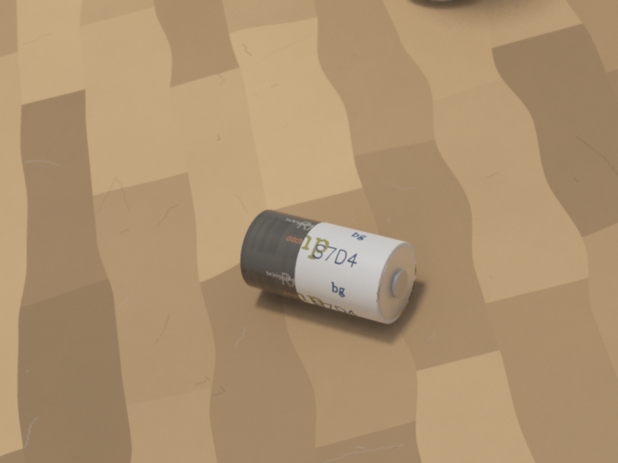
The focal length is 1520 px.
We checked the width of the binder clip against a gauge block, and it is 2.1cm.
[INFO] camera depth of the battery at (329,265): 46.6cm.
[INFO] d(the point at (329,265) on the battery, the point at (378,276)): 1.7cm.
